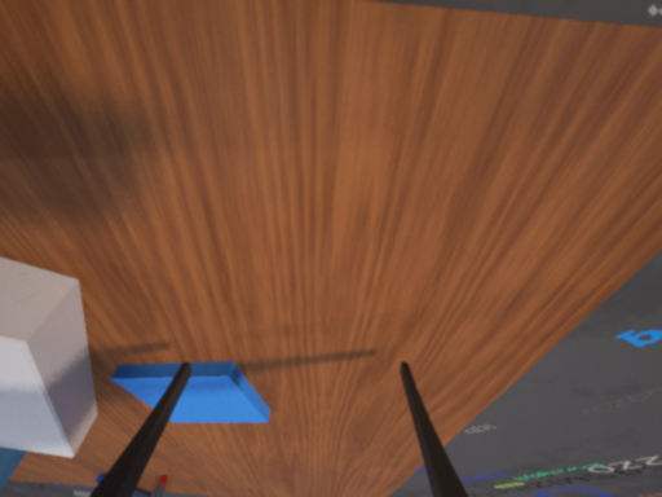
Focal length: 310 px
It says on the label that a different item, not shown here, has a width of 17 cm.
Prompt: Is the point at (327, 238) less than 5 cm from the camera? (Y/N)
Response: N.

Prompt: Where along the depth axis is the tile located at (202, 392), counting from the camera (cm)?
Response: 14 cm.

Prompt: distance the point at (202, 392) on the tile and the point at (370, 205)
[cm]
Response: 12 cm.

